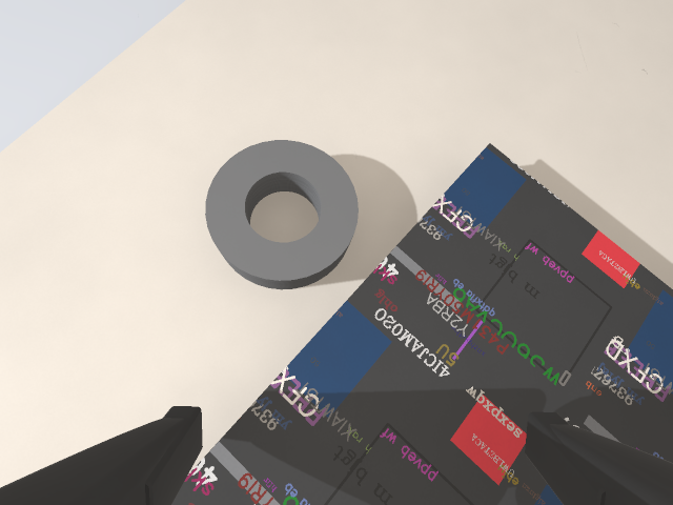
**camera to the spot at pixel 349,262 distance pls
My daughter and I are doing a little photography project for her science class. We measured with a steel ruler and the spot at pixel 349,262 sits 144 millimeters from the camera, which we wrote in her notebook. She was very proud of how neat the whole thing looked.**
144 millimeters

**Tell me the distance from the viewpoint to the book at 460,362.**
About 118 millimeters

